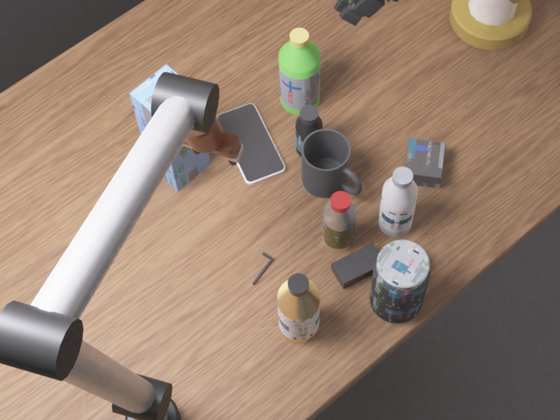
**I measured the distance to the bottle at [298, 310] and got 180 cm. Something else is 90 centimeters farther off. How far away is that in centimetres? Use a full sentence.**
It works out to 270 centimeters.

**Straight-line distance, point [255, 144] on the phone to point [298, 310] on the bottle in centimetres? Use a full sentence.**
Measured point to point, point [255, 144] on the phone and point [298, 310] on the bottle are 47.3 centimeters apart.

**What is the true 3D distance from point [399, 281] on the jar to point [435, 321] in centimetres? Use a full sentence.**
Point [399, 281] on the jar and point [435, 321] are 142.6 centimeters apart.

